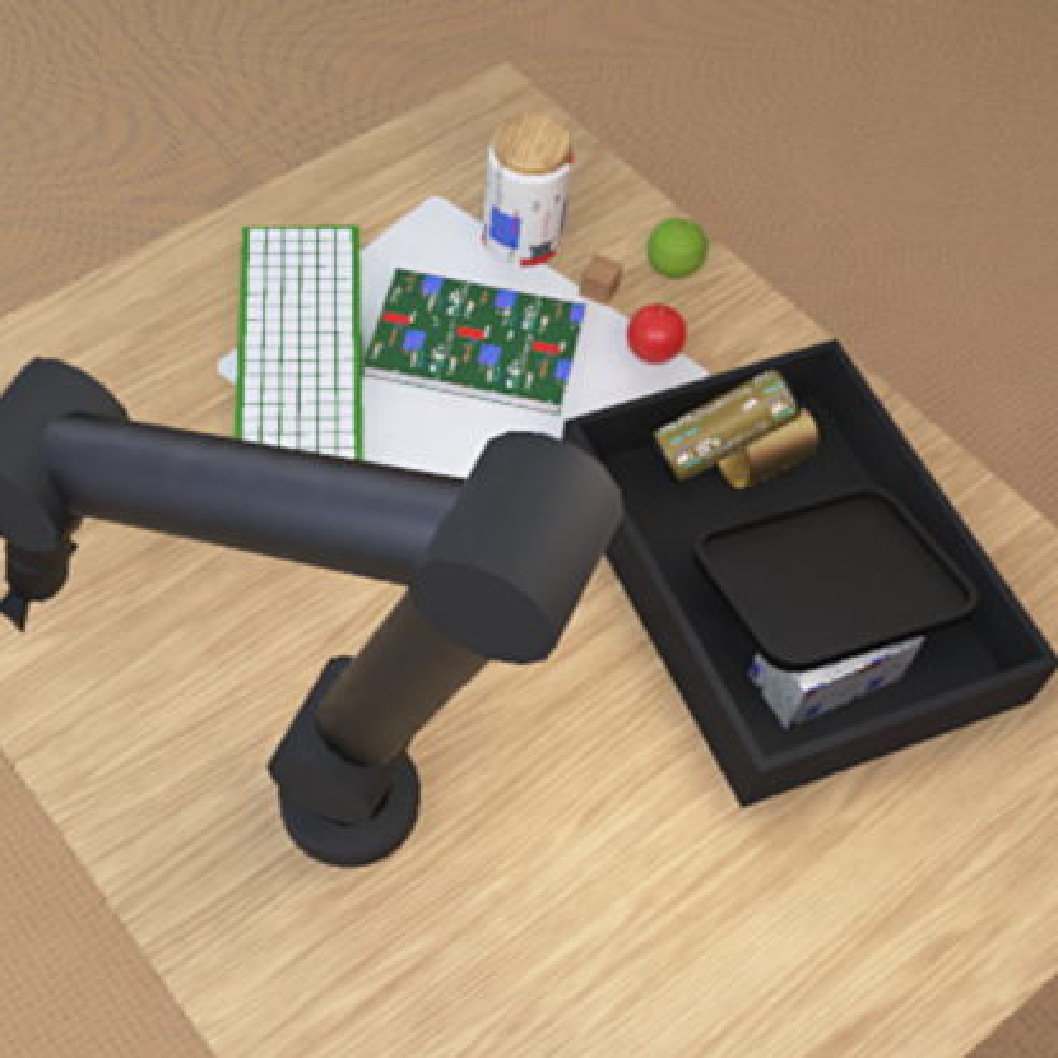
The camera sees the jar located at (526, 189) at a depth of 155 centimetres.
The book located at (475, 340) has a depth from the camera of 158 centimetres.
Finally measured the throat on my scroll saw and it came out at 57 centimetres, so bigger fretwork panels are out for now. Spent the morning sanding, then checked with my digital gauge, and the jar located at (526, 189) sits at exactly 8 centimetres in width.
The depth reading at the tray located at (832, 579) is 131 centimetres.
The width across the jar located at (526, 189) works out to 8 centimetres.
